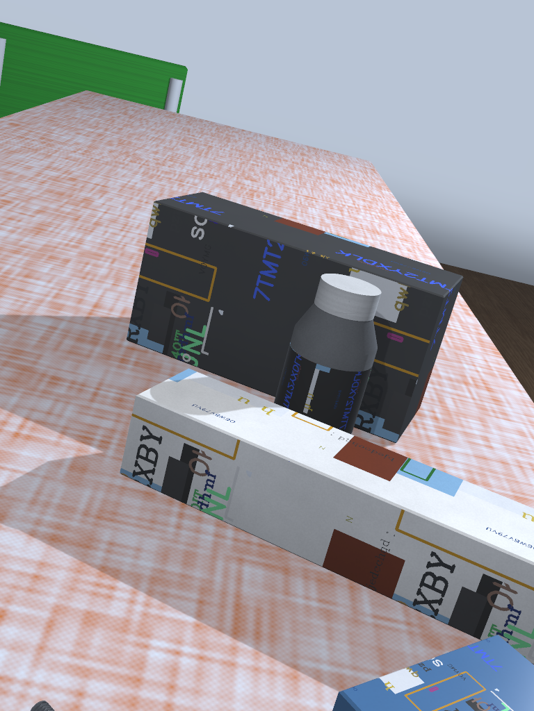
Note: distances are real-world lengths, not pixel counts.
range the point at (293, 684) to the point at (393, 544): 7.4 centimetres
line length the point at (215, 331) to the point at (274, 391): 4.9 centimetres
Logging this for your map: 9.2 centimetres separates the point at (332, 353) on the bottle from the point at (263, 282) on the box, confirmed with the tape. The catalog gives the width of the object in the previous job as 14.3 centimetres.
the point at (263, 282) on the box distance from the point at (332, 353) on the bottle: 9.2 centimetres
